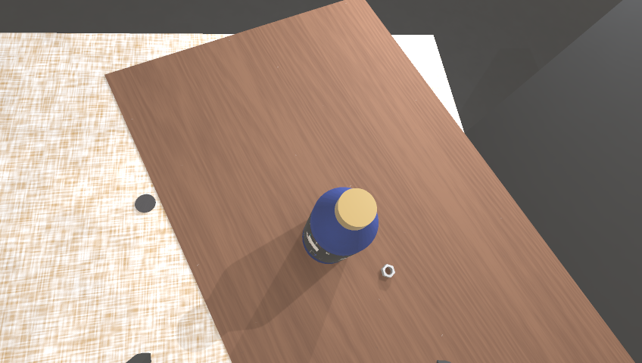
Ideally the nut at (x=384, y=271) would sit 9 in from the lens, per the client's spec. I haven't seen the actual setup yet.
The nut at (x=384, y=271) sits 14 in from the camera.
